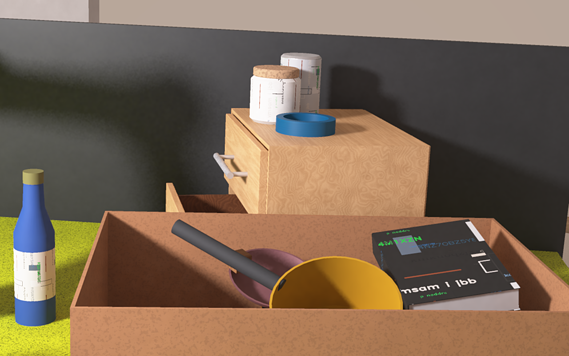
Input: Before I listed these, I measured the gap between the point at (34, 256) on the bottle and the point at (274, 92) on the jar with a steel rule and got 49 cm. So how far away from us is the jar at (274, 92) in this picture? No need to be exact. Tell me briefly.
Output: 161 cm from the camera.
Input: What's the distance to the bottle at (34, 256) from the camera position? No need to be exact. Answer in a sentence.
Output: The camera is 138 cm from the bottle at (34, 256).
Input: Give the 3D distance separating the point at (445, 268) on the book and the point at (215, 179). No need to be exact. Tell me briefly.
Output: 76 cm
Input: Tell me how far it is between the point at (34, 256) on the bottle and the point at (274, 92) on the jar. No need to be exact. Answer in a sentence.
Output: It comes to 49 cm.
